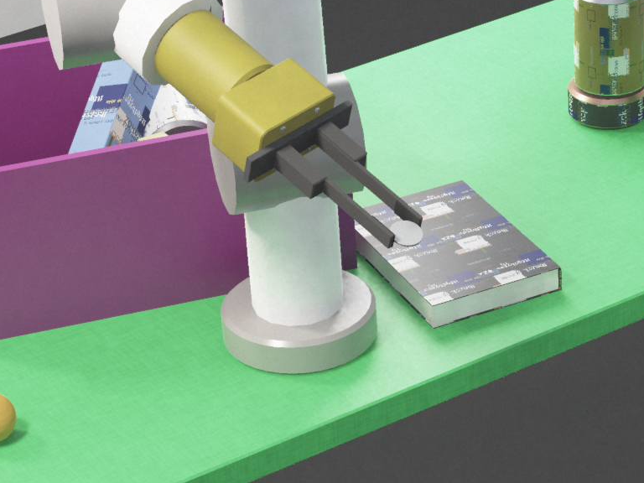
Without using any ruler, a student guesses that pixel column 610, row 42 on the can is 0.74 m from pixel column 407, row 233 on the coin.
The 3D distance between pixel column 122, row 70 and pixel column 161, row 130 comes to 0.07 m.
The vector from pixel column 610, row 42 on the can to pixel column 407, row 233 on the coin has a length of 0.78 m.
